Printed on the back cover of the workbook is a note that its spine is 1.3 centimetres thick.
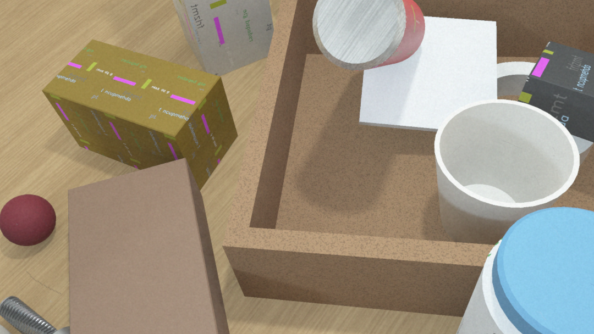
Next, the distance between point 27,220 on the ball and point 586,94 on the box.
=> 39.5 centimetres
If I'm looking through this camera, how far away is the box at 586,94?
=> 34.8 centimetres
